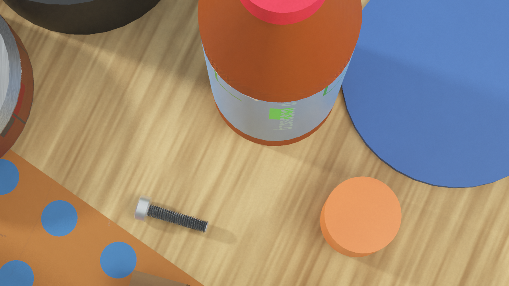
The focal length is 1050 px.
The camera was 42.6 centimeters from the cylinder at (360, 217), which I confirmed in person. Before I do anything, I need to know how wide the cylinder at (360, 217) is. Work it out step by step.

Distance from the camera = 42.6 cm (given)
Edges: (325, 239), (394, 193)
Apparent span = sqrt((394 - 325)^2 + (239 - 193)^2) = 83 px
Physical span = distance from the camera * apparent span / focal length = 42.6 * 83 / 1050 = 3.4 cm
